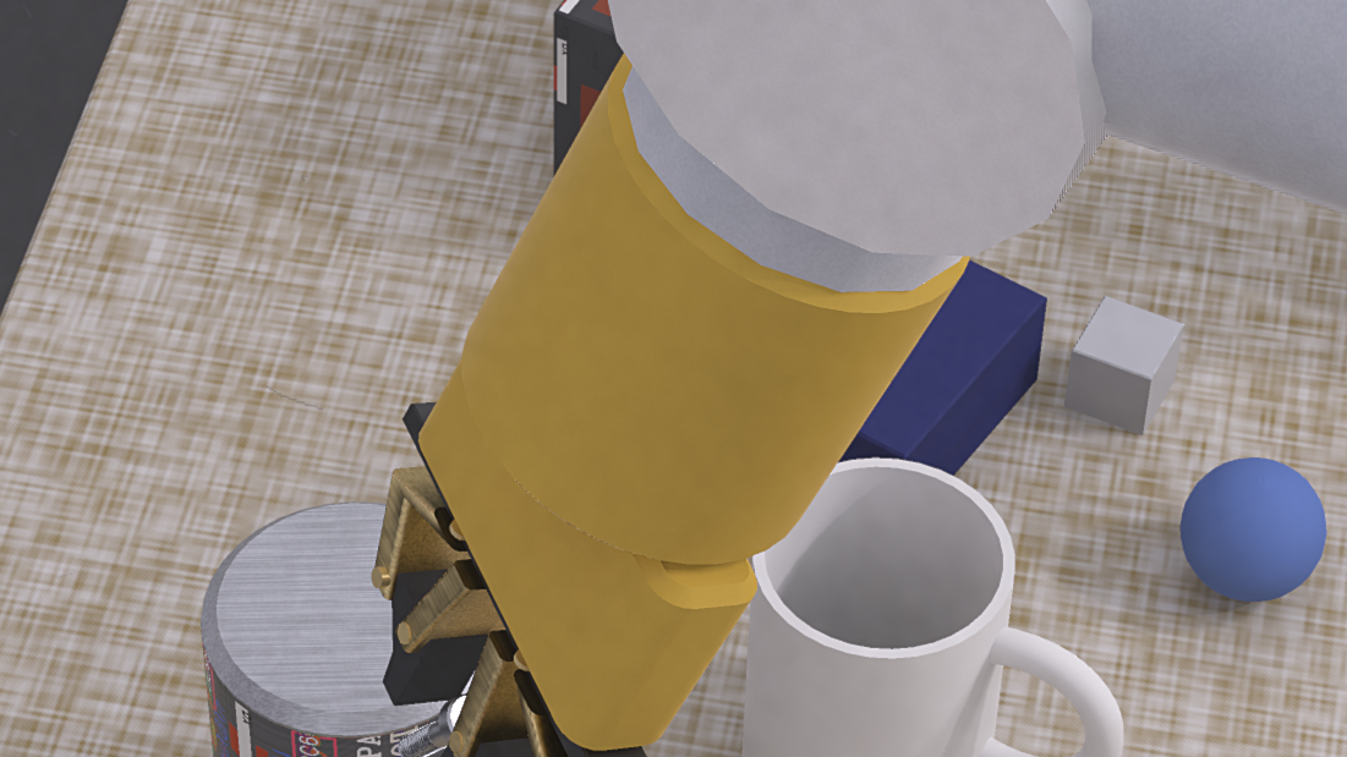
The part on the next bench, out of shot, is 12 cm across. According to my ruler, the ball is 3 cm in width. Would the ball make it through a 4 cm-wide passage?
Yes.
